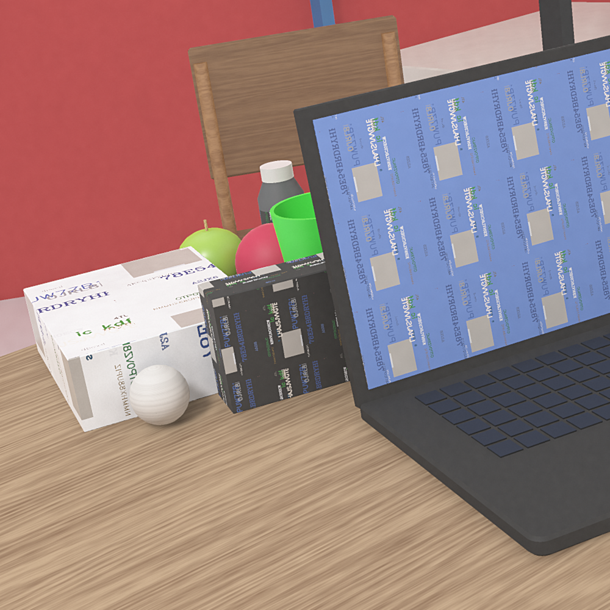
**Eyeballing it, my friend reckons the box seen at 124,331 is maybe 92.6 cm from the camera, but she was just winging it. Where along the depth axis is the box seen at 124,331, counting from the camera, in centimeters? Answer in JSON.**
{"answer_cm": 93.9}

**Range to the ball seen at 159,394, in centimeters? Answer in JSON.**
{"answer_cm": 89}

